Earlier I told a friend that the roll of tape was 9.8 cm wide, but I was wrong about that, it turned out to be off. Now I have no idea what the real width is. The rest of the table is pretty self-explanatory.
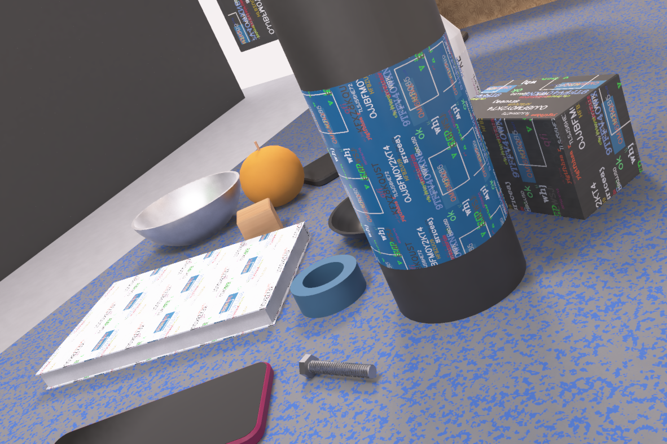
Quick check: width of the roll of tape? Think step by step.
Depth ~ 48.1 cm
Edge pixels: (296, 302), (360, 270)
Size in the image = sqrt((360 - 296)**2 + (302 - 270)**2) = 72 px
Focal length ~ 690 px
True size = depth * size in the image / focal length = 48.1 * 72 / 690 = 5.0 cm
